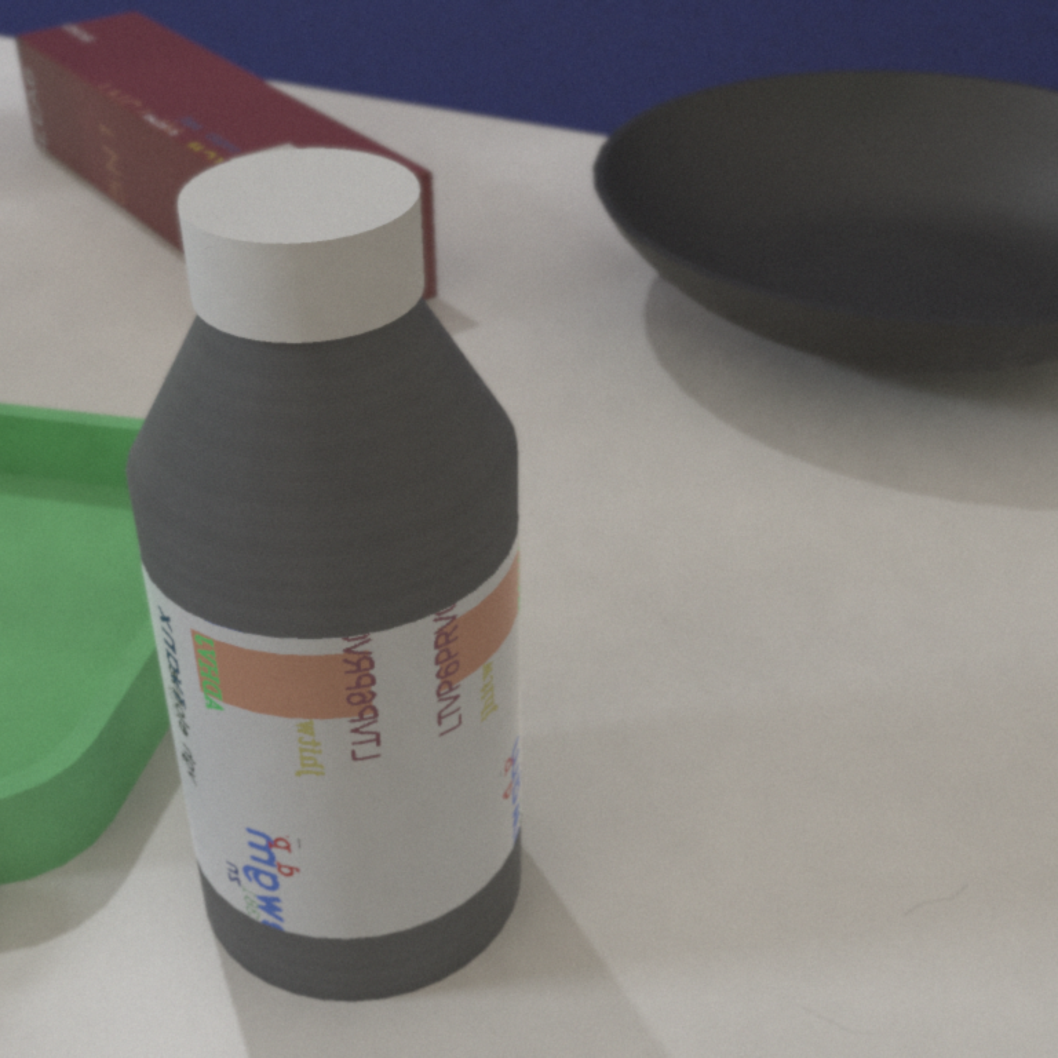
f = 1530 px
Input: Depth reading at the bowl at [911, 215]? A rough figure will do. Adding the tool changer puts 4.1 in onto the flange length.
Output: 18 in.
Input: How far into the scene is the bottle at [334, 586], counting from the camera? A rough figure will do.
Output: 8 in.
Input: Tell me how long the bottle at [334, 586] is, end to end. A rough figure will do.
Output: 5 in.
